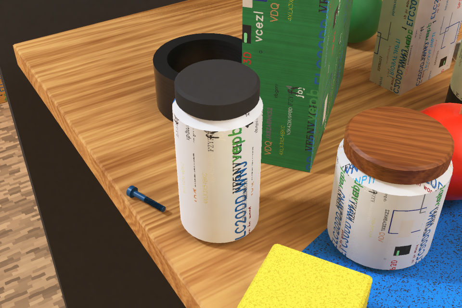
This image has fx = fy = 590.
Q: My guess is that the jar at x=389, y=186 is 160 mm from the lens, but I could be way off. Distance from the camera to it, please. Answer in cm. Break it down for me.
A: True span ≈ 7.4 cm
Edges: (334, 171), (442, 204)
Span in the image = √((442 - 334)² + (204 - 171)²) = 113 px
Distance from the camera = focal length × true span / span in the image = 590 × 7.4 / 113 = 38.6 cm
